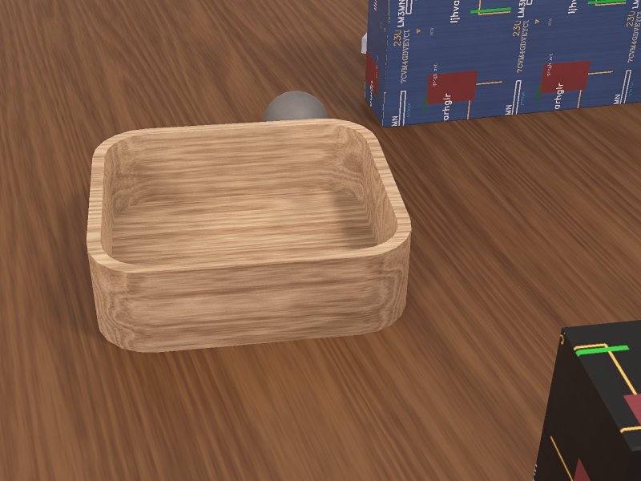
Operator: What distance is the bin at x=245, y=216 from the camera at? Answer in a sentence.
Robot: In camera coordinates, the bin at x=245, y=216 has a depth of 707 mm.
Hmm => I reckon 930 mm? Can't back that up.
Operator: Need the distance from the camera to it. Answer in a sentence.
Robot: The distance between the lens and the bin at x=245, y=216 is 707 mm.
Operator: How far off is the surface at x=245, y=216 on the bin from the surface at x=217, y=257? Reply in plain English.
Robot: Straight-line distance, the surface at x=245, y=216 on the bin to the surface at x=217, y=257: 52 mm.
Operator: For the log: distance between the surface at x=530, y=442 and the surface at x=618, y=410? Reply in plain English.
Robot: Straight-line distance, the surface at x=530, y=442 to the surface at x=618, y=410: 225 mm.
